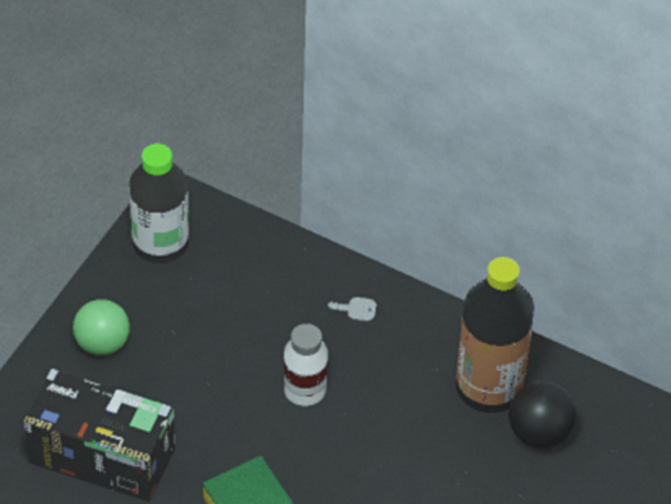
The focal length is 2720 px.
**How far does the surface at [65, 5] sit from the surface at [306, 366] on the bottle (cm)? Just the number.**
137

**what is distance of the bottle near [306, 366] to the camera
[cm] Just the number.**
270

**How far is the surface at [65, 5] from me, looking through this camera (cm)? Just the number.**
394

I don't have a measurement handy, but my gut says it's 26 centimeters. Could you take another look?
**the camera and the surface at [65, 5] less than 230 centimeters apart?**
nope

